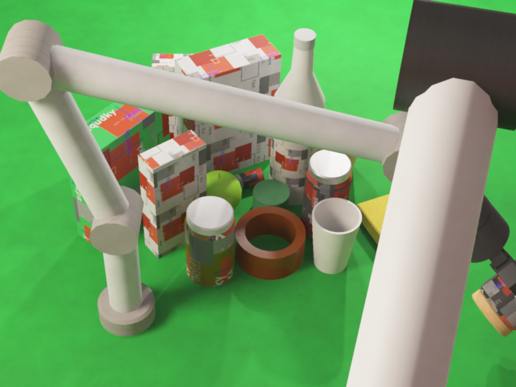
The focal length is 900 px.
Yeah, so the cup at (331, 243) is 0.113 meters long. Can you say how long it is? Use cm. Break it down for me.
Actual size: about 11.3 cm (from the question)
Answer: 11.3 cm
